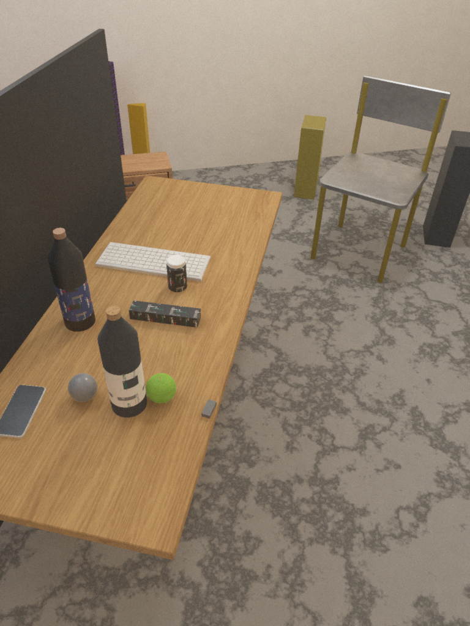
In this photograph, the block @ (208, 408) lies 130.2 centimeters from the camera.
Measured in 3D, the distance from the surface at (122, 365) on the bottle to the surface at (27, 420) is 30.4 centimeters.
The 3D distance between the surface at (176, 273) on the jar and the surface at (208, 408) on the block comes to 47.6 centimeters.
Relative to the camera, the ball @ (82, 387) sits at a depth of 127.8 centimeters.
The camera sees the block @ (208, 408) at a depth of 130.2 centimeters.
